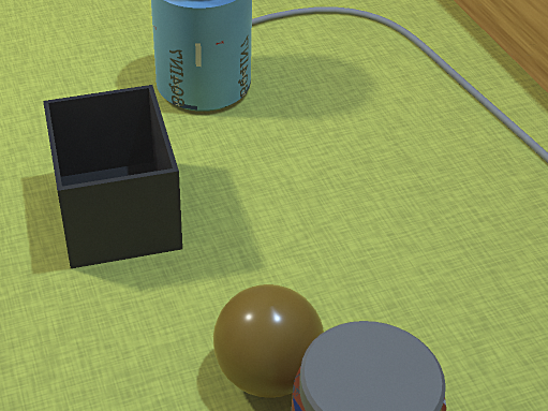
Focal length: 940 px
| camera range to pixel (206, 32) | 72.6 centimeters |
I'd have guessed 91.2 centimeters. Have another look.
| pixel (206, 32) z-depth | 72.6 centimeters |
